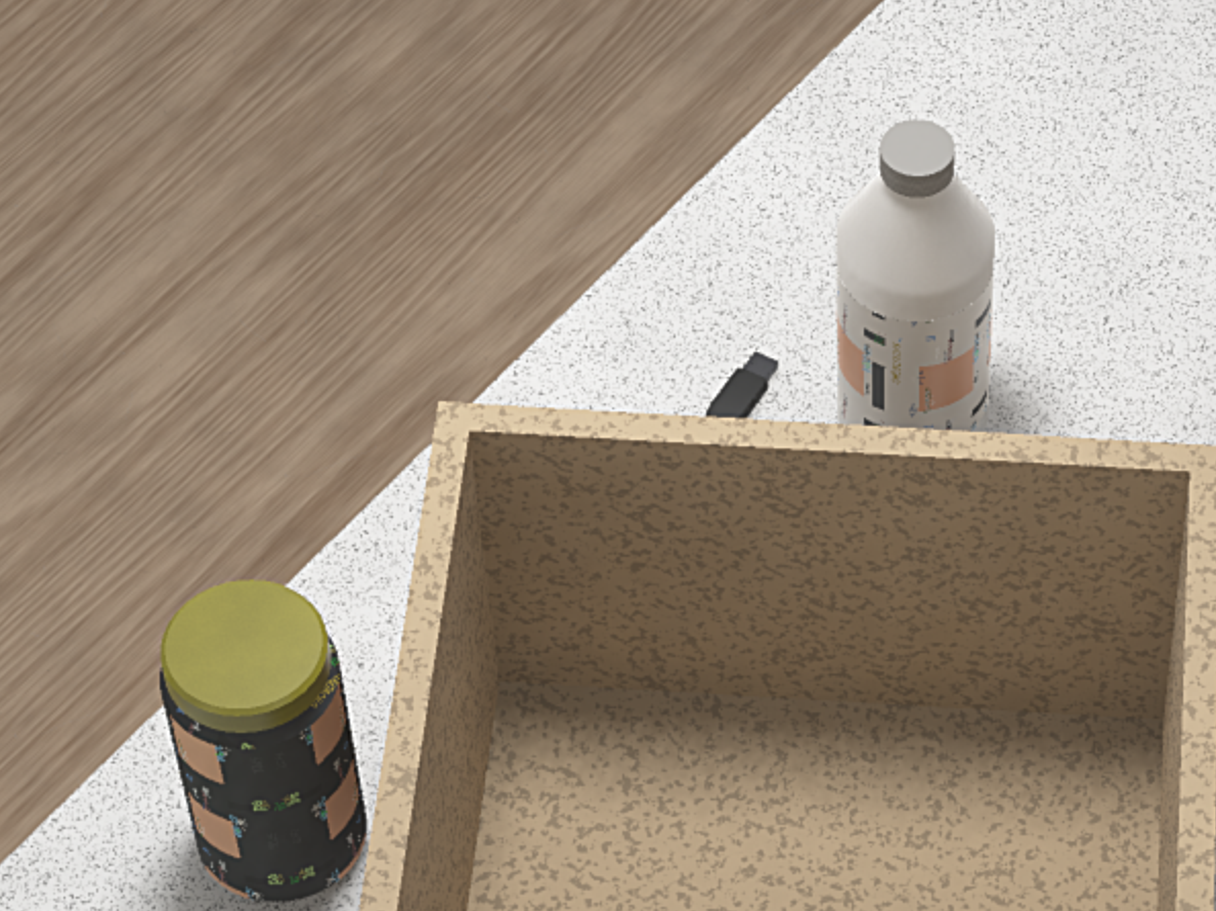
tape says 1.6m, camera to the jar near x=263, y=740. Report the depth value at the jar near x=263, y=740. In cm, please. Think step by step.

Depth = 160.0 cm (from the question)
No estimate is needed, so the answer is 160.0 cm.
